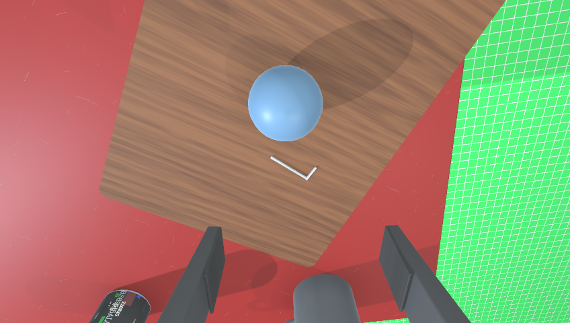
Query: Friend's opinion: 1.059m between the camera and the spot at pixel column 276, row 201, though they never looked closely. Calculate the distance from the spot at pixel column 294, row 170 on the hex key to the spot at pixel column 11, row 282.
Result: Approx. 0.423m
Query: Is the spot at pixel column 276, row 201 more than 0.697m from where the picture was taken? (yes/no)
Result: No
